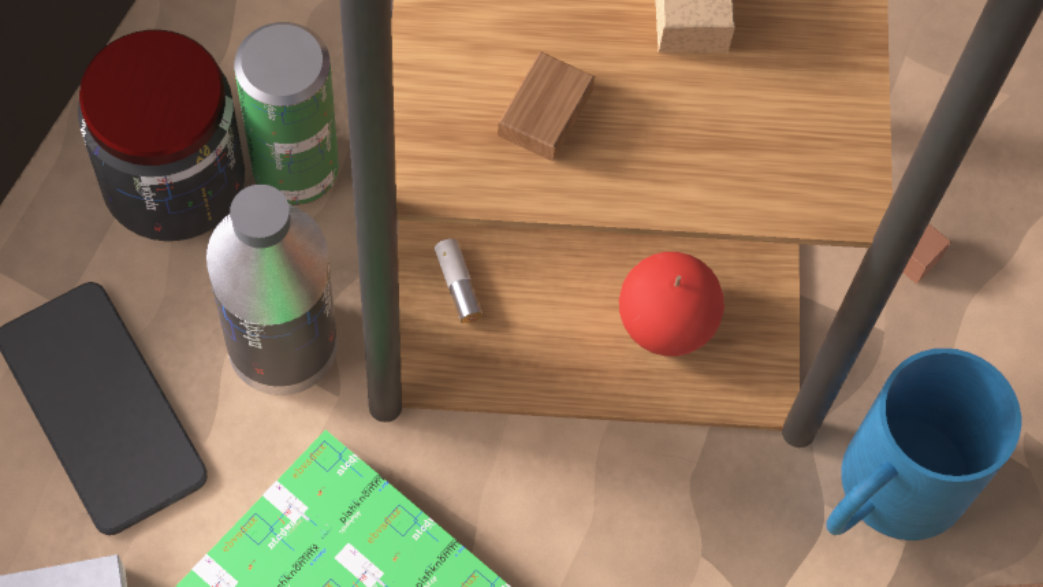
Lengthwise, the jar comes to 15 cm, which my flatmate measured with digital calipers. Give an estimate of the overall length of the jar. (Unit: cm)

It's 15 cm long.

